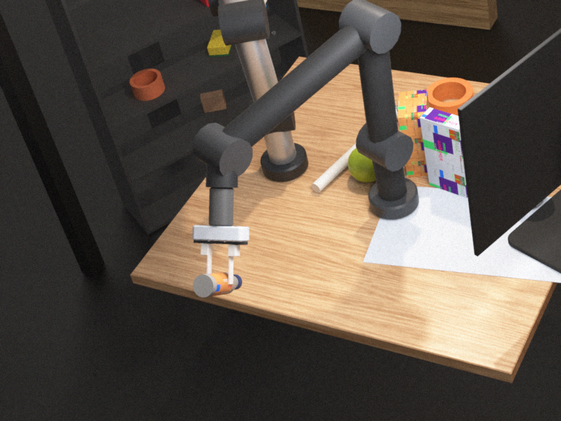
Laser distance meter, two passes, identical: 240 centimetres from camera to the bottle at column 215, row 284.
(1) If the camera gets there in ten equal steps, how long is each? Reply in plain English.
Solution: It works out to 24 centimetres.
